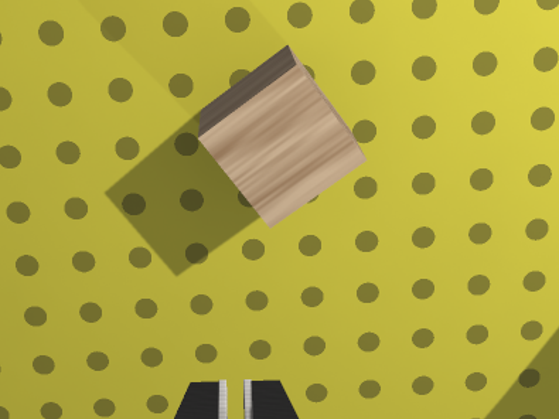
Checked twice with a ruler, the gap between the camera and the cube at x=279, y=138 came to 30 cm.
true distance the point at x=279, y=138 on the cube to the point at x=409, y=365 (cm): 13.8
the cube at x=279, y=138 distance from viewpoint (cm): 30
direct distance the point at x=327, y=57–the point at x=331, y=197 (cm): 5.8
